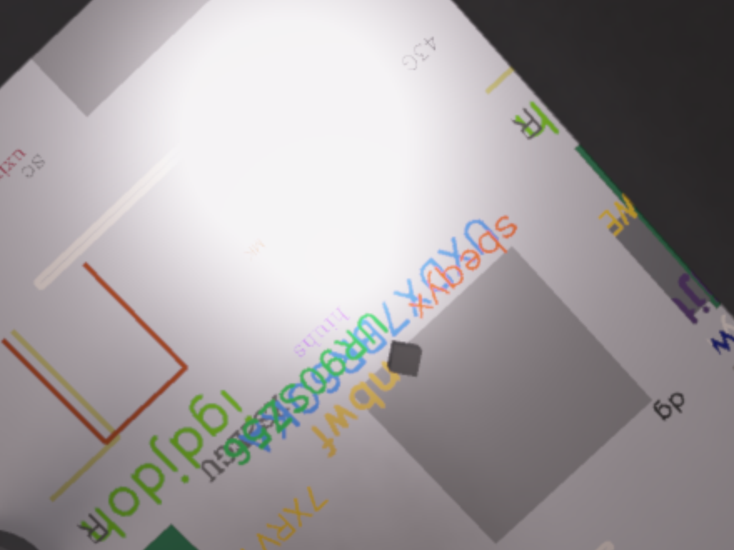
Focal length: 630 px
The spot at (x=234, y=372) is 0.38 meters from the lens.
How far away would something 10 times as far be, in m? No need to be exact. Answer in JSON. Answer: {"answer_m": 3.8}
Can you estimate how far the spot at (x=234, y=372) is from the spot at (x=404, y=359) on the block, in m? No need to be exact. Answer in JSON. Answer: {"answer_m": 0.1}
